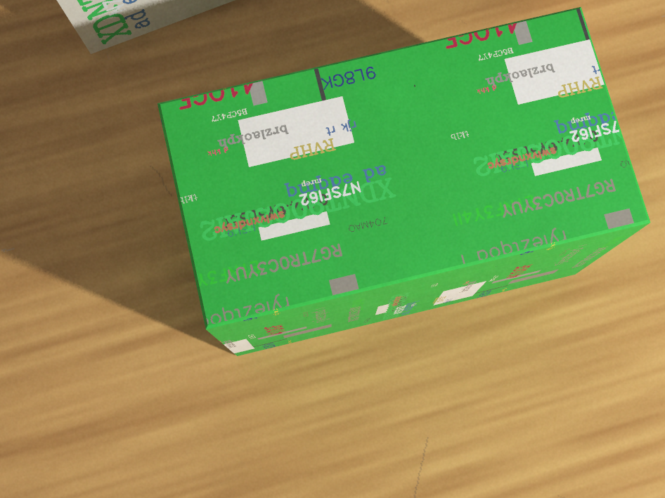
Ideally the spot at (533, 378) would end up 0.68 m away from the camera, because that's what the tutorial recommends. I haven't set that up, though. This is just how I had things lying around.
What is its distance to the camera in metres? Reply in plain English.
Close to 0.3 m.

